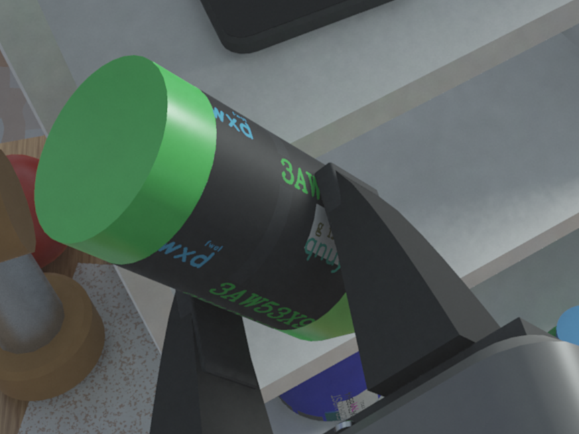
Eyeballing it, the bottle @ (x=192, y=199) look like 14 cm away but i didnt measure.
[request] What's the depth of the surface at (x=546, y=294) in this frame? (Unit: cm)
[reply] approximately 63 cm
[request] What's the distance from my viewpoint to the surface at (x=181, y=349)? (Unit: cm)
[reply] approximately 27 cm
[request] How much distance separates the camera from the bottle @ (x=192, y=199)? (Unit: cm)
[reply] approximately 23 cm
